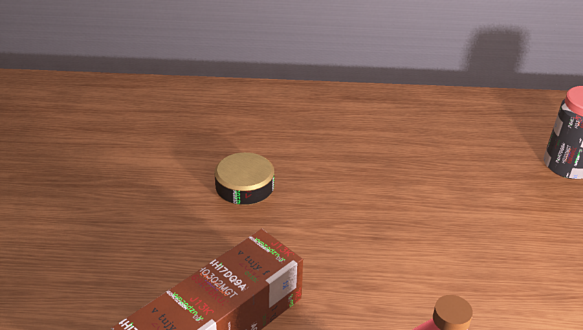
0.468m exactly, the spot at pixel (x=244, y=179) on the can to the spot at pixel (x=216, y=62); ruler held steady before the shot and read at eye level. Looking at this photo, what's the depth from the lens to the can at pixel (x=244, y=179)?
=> 0.911m
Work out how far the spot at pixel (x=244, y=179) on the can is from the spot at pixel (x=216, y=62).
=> 0.468m
